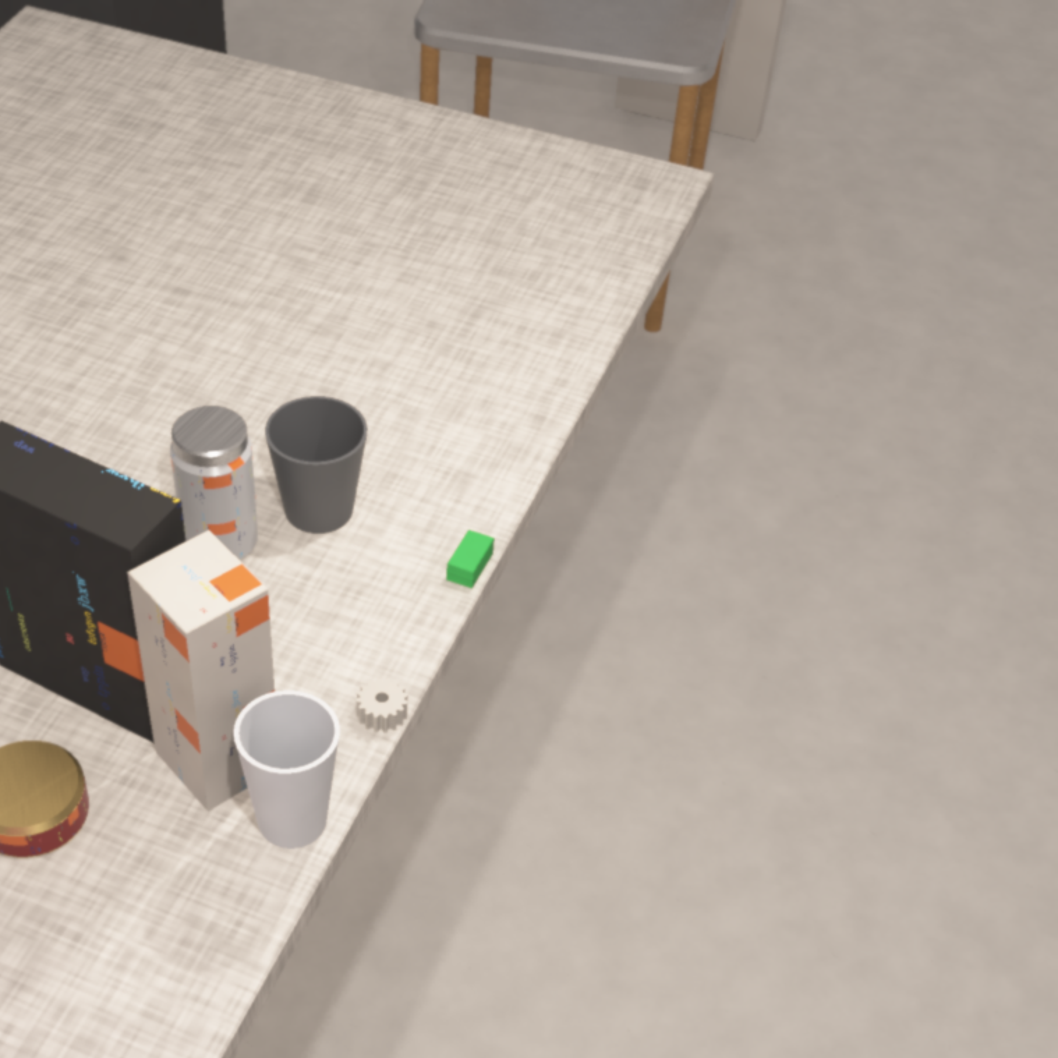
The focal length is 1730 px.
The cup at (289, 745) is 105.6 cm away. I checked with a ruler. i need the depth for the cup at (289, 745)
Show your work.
Distance = 105.6 cm (your figure)
There's nothing to calculate: the depth is 105.6 cm.
